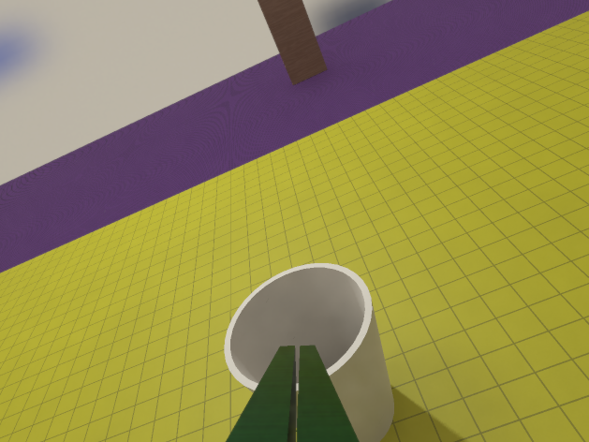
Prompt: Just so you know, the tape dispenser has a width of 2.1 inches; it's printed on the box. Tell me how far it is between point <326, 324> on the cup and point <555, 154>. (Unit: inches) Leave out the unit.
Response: 8.9

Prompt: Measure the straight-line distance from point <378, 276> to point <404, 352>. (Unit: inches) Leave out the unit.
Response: 2.5

